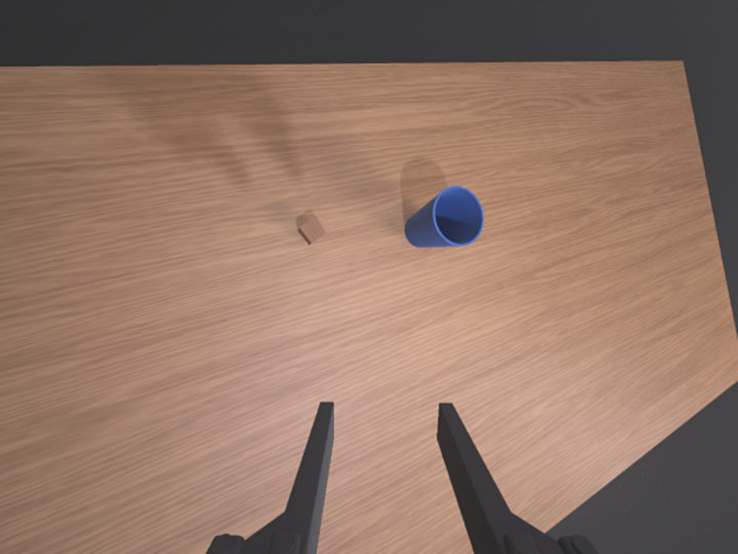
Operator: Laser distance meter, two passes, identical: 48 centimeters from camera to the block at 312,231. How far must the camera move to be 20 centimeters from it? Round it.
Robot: That would be 28 centimeters.
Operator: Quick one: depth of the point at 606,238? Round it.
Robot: 78 centimeters from the camera.
